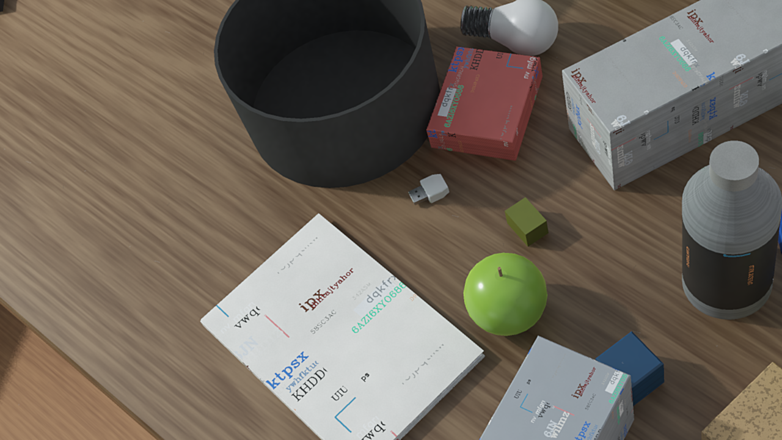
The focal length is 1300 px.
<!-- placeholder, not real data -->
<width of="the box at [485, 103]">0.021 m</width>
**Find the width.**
0.075 m.

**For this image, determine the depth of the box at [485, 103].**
1.037 m.

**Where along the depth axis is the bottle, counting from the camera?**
0.836 m.

